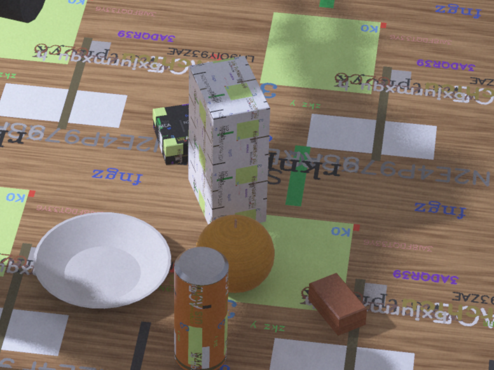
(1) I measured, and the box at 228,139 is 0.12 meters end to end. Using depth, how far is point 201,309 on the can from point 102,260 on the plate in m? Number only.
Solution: 0.15
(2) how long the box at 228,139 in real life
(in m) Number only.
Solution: 0.12
